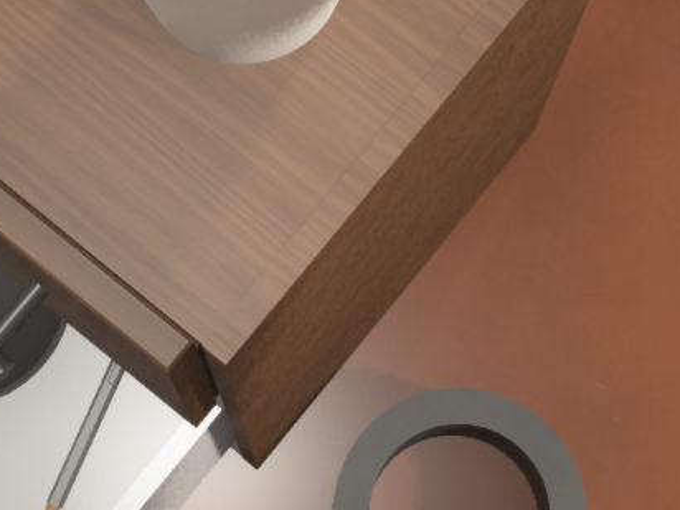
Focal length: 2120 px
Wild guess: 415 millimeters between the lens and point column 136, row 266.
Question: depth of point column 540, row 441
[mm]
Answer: 900 millimeters

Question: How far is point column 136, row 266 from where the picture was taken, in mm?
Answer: 613 millimeters

